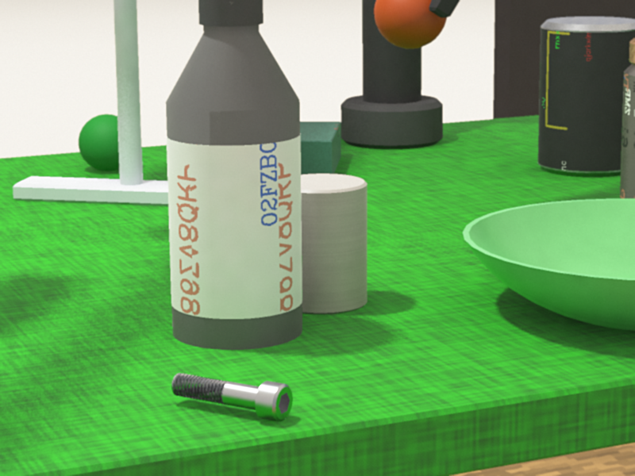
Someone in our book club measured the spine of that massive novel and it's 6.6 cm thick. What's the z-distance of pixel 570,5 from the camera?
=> 294.2 cm
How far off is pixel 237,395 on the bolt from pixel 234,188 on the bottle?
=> 11.7 cm
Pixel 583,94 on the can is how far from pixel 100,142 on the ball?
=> 35.2 cm
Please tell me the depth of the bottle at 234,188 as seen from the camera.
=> 73.2 cm
